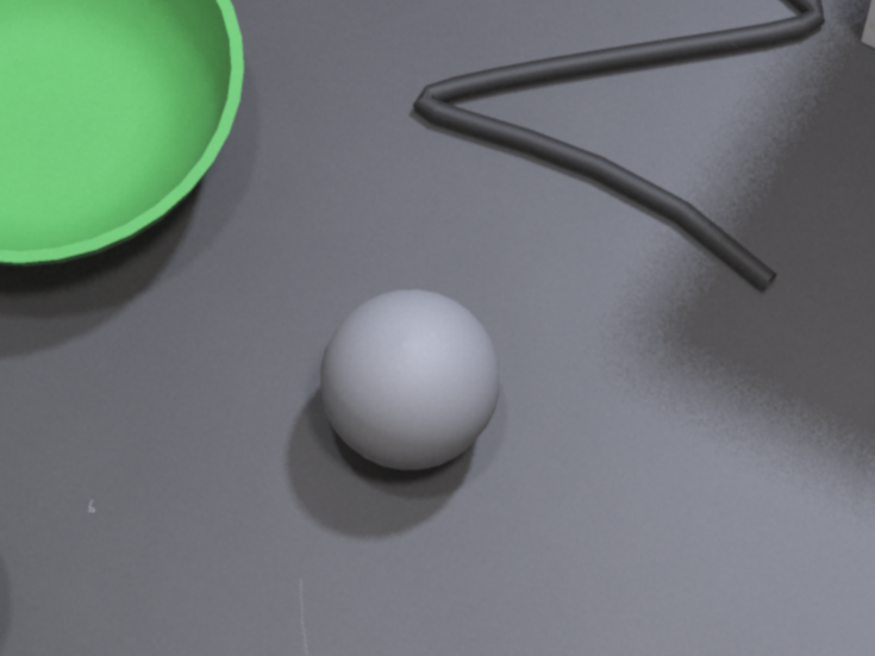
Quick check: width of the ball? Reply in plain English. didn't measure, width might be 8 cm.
Close to 4 cm.

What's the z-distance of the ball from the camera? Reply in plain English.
I'd estimate 60 cm.

